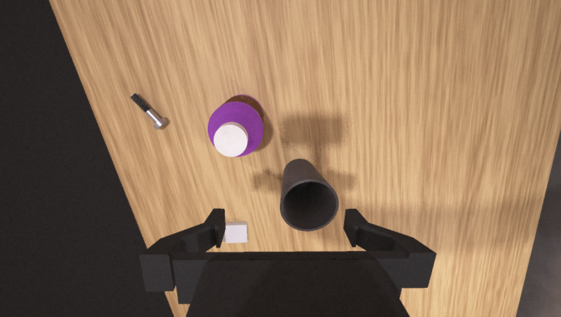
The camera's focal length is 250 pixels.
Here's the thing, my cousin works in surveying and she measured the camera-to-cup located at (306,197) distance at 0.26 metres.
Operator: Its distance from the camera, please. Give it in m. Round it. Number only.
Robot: 0.26
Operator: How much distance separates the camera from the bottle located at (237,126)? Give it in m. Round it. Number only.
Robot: 0.16
